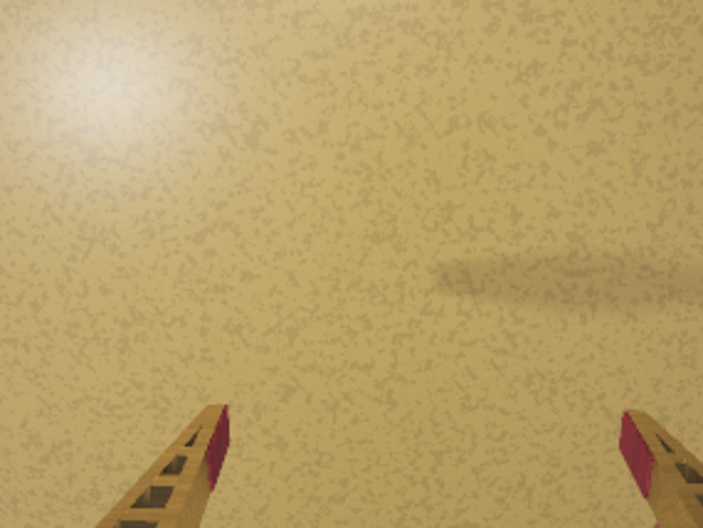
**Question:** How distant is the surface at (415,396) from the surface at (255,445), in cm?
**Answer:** 6.7 centimetres

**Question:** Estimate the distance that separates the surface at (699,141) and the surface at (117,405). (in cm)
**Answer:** 23.6 centimetres

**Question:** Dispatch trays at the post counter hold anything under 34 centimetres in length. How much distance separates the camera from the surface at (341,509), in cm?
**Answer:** 29.1 centimetres

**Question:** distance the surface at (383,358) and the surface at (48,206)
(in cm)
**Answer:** 13.5 centimetres

